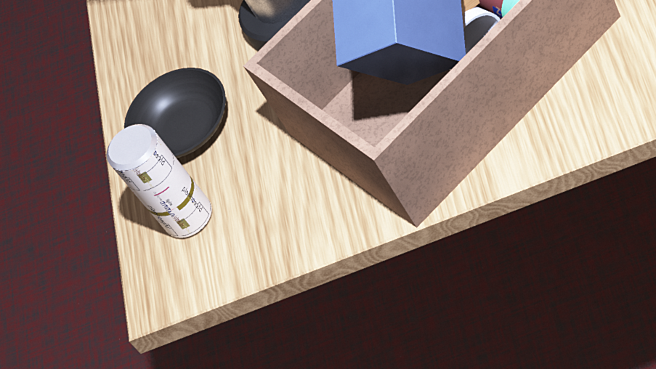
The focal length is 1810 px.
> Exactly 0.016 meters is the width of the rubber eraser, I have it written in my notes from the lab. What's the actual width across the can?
~0.05 meters
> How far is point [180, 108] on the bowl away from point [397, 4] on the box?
~0.36 meters
